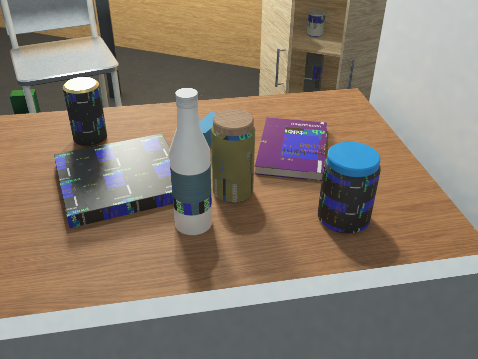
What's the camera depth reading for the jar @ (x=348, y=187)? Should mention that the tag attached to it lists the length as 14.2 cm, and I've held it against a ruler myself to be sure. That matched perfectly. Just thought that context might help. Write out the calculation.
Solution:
Real span = 14.2 cm, as given
Opposite edges: (341, 232), (356, 142)
Span in the image = sqrt((356 - 341)^2 + (232 - 142)^2) = 91 px
Focal length: about 520 px
Distance = focal length * real span / span in the image = 520 * 14.2 / 91 = 81.1 cm
